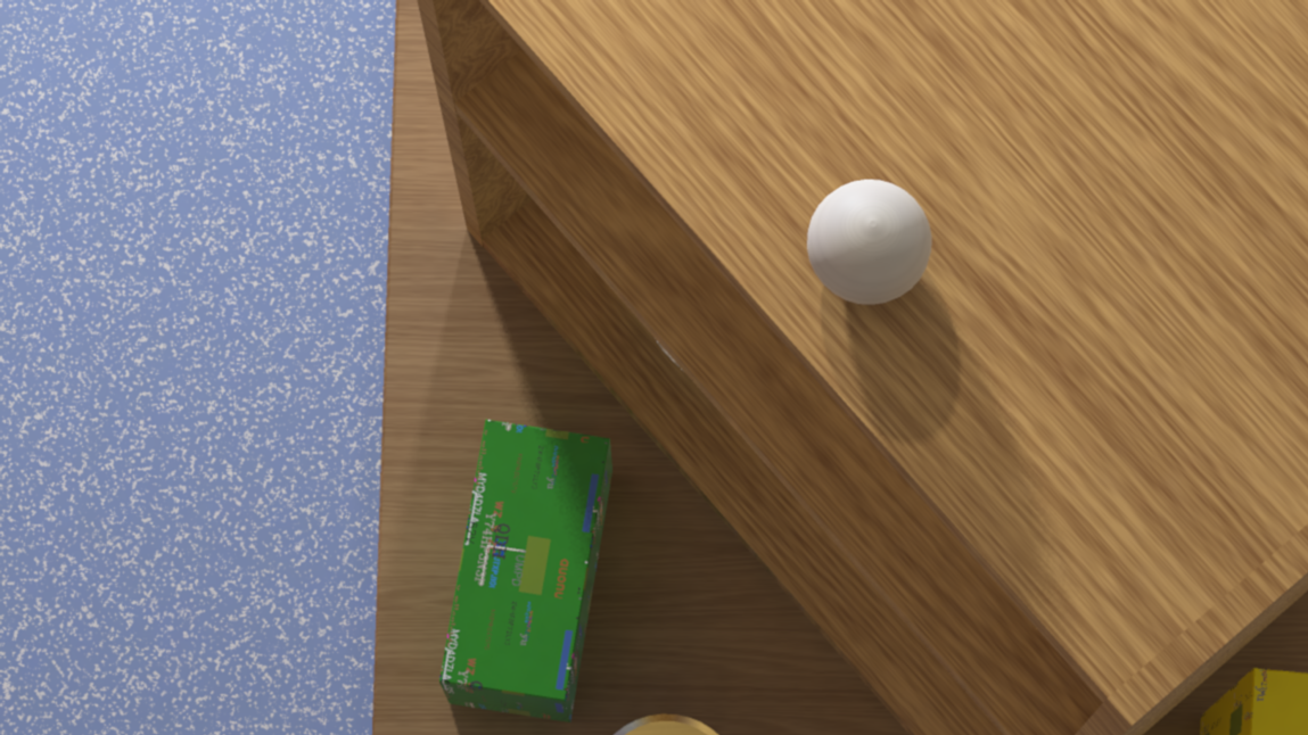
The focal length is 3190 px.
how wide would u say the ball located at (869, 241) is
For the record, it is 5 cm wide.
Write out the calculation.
Actual size ≈ 5.0 cm (your figure)
So the width is 5.0 cm.
